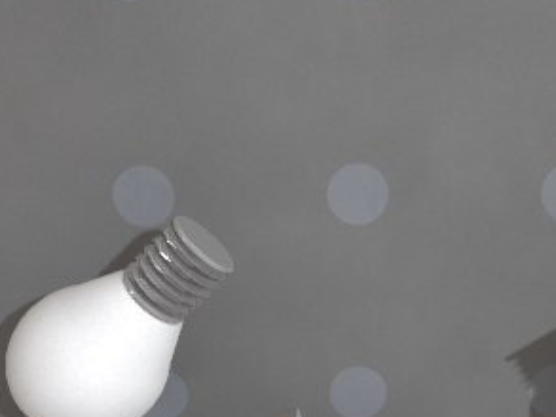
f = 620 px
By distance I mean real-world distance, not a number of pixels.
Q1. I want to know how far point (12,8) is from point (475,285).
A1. 0.123m.

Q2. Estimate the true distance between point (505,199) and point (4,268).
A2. 0.121m.

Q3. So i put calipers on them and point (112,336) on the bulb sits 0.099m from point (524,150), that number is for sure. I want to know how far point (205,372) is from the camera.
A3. 0.154m.

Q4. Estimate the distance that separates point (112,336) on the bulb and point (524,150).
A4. 0.099m.

